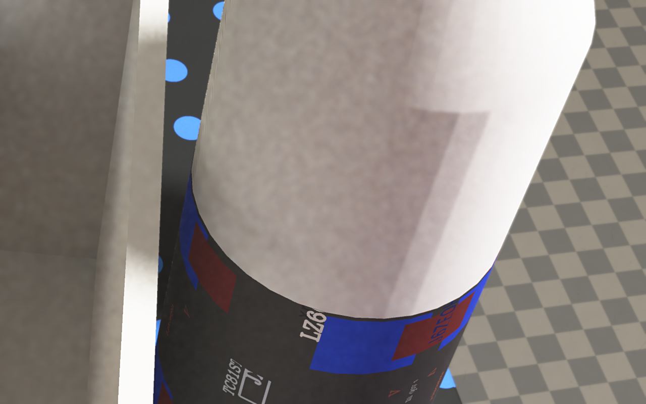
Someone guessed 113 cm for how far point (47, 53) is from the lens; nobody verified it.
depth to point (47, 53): 51.7 cm
